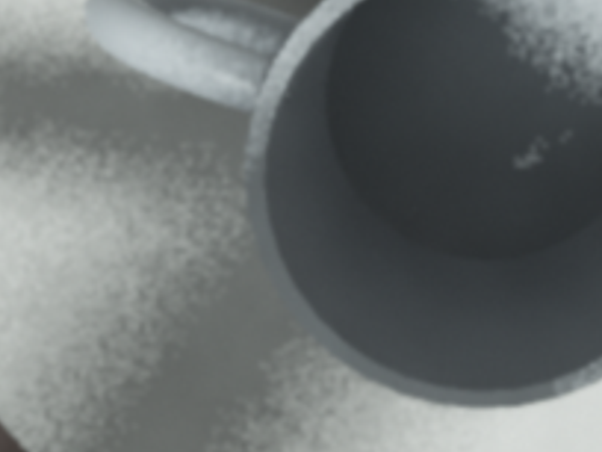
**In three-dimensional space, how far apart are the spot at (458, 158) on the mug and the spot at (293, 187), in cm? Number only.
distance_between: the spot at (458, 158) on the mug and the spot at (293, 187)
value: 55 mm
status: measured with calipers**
5.5

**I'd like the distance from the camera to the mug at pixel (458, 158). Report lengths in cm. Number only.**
26.6

